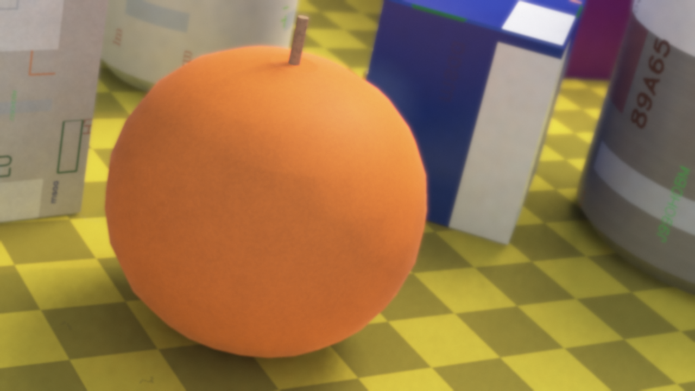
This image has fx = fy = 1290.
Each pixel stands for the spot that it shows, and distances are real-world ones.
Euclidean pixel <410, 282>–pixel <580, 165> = 12 cm.
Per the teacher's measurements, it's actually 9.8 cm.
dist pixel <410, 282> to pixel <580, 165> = 9.8 cm.
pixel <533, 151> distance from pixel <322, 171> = 9.2 cm.
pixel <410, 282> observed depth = 26.8 cm.
